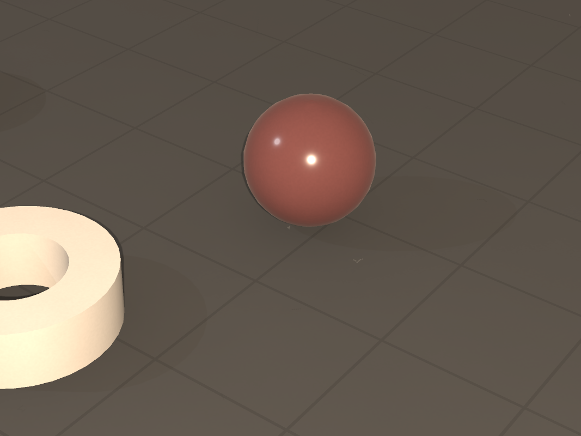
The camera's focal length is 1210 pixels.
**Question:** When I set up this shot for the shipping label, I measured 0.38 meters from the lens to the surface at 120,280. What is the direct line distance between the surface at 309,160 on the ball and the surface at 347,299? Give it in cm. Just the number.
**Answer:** 4.8

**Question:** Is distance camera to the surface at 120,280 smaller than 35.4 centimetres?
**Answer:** No.

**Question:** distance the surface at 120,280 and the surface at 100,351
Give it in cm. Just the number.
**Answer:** 2.3

